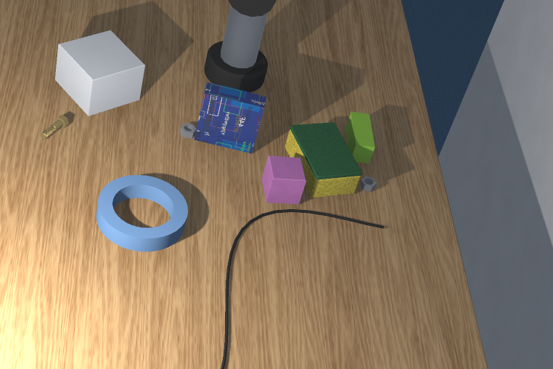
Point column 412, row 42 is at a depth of 3.06 metres.
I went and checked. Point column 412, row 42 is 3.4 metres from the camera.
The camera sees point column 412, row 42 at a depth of 3.4 metres.
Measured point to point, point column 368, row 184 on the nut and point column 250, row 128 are 0.2 metres apart.
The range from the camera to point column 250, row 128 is 1.66 metres.
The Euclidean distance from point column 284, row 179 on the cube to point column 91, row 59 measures 0.35 metres.
